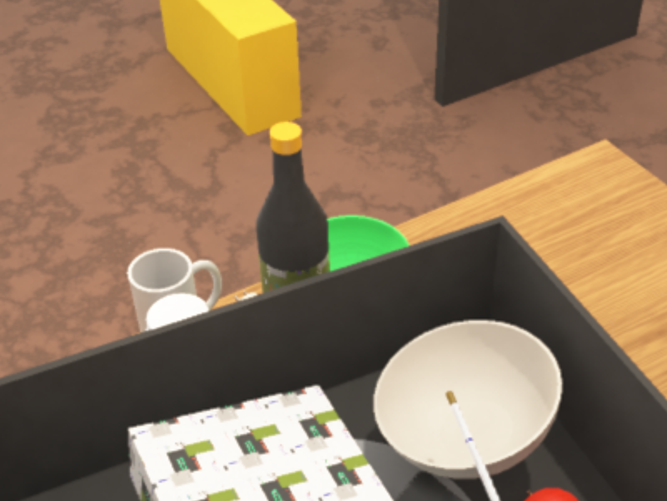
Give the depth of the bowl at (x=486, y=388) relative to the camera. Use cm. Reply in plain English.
The z-distance from the camera to the bowl at (x=486, y=388) is 109.1 centimetres.

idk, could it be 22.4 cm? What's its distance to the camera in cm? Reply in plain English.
Along the camera's viewing axis, the bowl at (x=486, y=388) is 109.1 centimetres out.

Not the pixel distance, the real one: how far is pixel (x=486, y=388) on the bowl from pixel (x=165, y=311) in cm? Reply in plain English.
Pixel (x=486, y=388) on the bowl and pixel (x=165, y=311) are 34.4 centimetres apart.

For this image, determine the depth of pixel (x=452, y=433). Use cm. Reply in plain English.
Measured from the camera, pixel (x=452, y=433) is 106.4 centimetres away.

